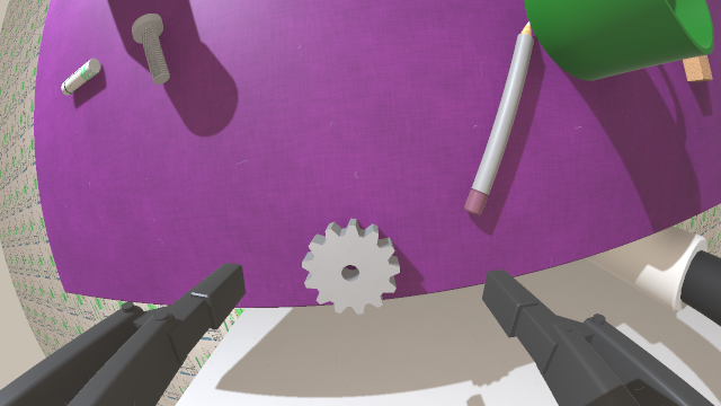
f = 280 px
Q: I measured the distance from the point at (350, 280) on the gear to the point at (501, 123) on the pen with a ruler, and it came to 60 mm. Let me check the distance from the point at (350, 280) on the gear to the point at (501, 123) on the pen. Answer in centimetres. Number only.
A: 6
